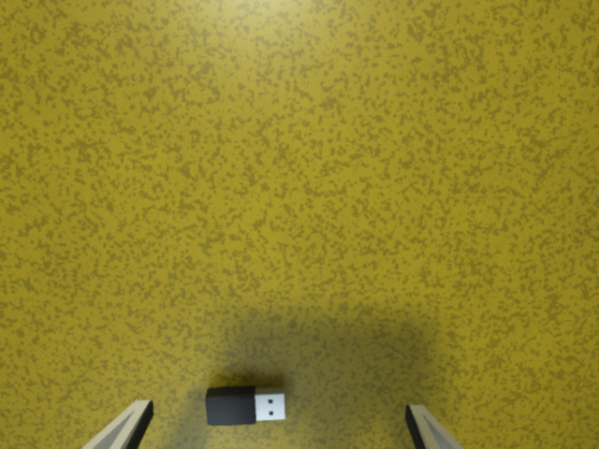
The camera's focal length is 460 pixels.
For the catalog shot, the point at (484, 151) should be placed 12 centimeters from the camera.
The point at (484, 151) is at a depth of 16.9 centimeters.
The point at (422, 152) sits 16.8 centimeters from the camera.
